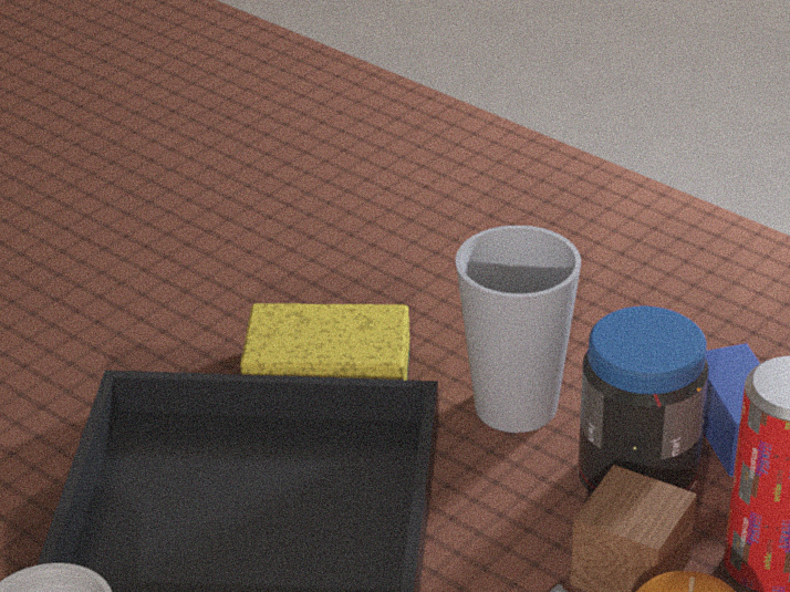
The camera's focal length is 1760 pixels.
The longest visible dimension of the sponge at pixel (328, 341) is 4 inches.
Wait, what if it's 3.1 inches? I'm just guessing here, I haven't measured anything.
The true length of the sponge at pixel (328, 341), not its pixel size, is 4 inches.
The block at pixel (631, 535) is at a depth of 37.4 inches.
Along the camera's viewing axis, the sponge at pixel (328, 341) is 43.4 inches out.
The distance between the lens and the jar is 38.6 inches.
